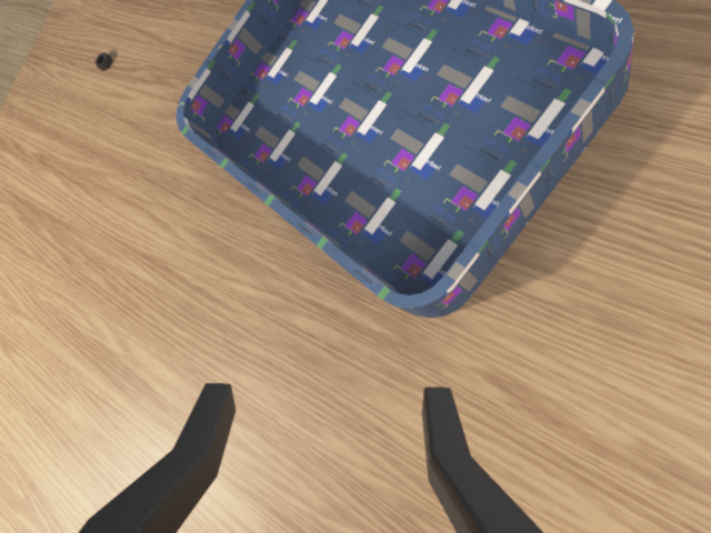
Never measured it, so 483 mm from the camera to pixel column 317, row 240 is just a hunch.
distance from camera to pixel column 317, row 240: 348 mm.
